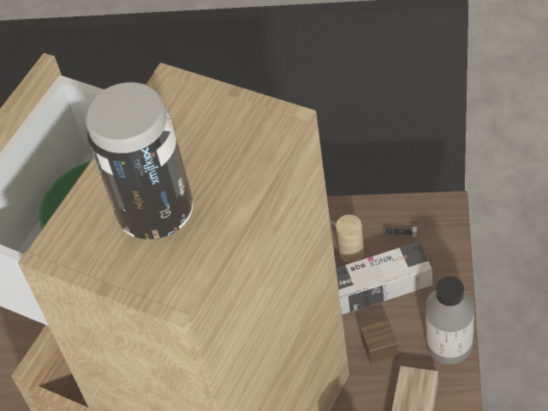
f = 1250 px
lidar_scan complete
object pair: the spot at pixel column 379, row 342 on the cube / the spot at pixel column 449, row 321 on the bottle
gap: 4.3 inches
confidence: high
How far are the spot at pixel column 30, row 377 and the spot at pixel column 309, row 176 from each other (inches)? 18.8 inches.
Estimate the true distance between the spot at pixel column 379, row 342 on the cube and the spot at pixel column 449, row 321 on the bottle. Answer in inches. 4.3 inches.
